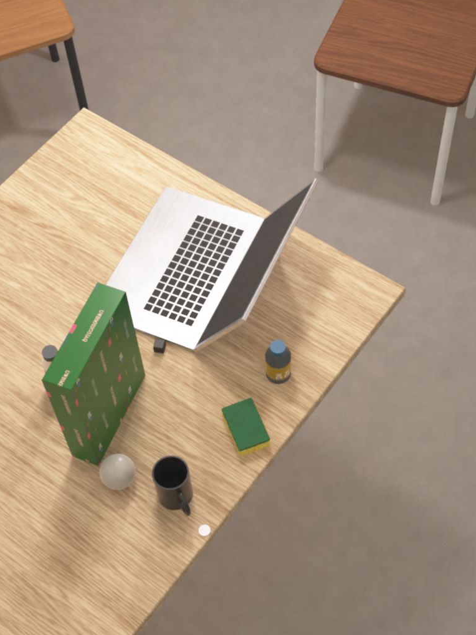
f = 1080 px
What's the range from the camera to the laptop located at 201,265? 228 cm.
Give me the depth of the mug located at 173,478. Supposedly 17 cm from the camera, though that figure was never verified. 204 cm.
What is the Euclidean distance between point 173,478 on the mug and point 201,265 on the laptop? 48 cm.
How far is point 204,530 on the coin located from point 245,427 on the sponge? 21 cm.
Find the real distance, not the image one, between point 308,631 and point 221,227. 103 cm.
